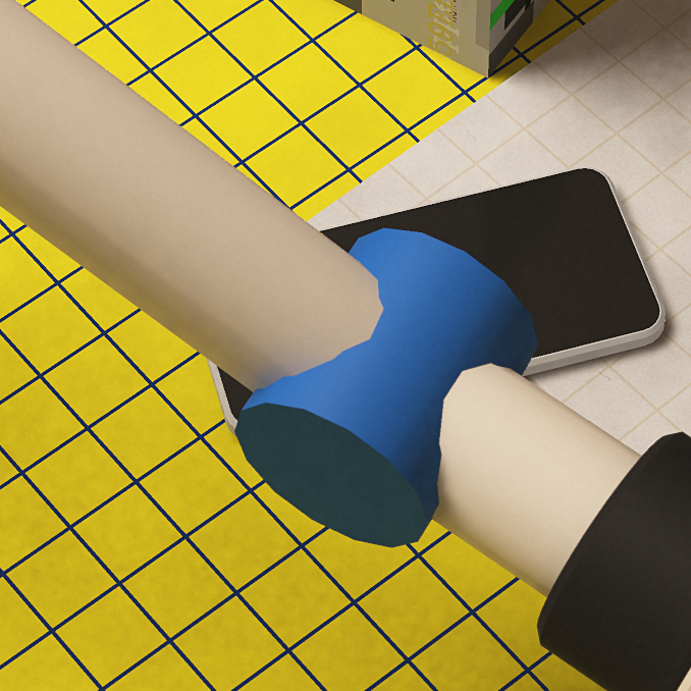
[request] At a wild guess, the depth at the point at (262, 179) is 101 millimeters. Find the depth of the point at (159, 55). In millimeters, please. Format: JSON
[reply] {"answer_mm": 1044}
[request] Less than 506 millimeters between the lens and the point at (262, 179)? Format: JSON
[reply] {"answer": false}
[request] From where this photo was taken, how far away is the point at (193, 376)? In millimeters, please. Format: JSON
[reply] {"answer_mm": 971}
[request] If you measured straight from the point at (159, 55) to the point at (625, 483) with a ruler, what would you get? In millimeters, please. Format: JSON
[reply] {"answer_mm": 354}
